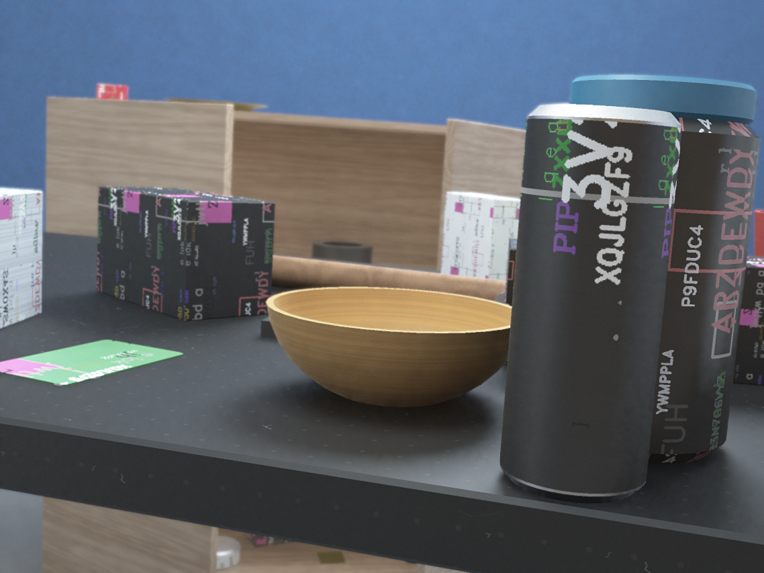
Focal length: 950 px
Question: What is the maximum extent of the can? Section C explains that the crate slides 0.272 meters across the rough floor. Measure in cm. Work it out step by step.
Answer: Distance ≈ 31.6 cm
Edges: (572, 502), (605, 106)
Apparent size = √((605 - 572)² + (502 - 106)²) = 397 px
Real size = distance · apparent size / focal length = 31.6 · 397 / 950 = 13.2 cm
